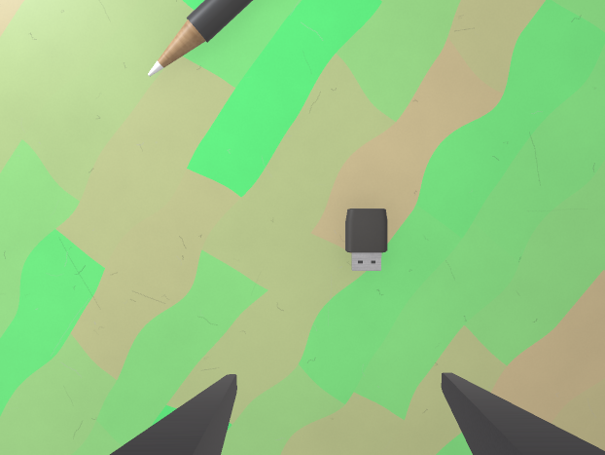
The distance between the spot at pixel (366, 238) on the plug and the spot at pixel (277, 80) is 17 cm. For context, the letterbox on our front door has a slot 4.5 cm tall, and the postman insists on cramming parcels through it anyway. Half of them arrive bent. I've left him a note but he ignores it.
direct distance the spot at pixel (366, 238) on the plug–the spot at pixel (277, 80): 17 cm
